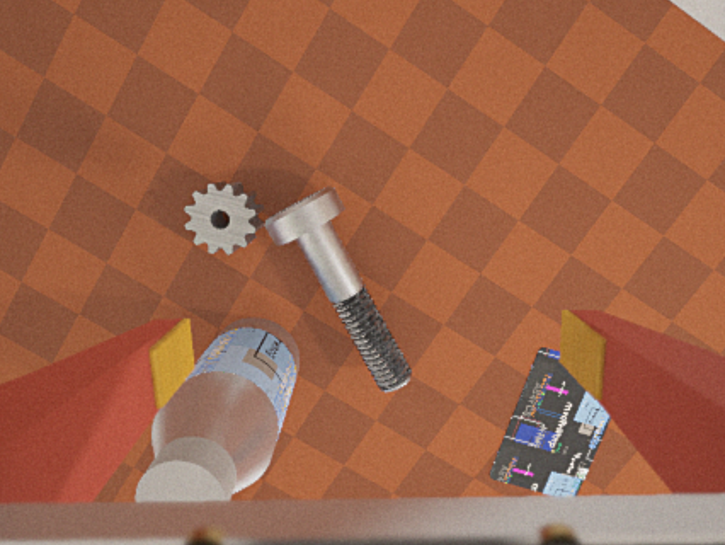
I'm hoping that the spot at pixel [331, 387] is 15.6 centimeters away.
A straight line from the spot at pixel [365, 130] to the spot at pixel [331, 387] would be 14.3 centimeters long.
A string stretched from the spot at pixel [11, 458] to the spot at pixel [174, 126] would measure 19.6 centimeters.
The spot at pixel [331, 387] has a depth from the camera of 26.3 centimeters.
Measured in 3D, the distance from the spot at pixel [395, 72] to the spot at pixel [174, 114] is 11.3 centimeters.
